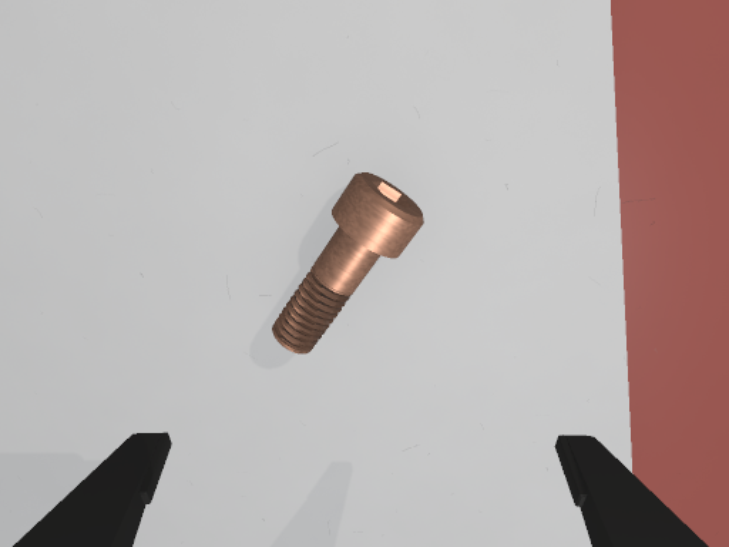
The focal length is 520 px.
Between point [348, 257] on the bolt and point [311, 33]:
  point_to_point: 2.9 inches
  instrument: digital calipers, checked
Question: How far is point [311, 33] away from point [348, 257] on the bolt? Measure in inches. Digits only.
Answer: 2.9

